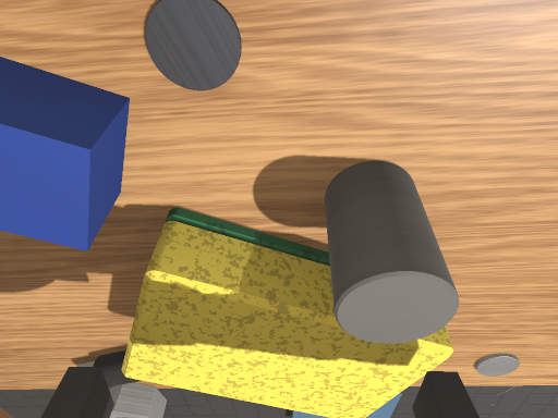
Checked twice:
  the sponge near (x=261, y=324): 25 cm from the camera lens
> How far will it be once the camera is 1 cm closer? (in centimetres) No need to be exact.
24 cm
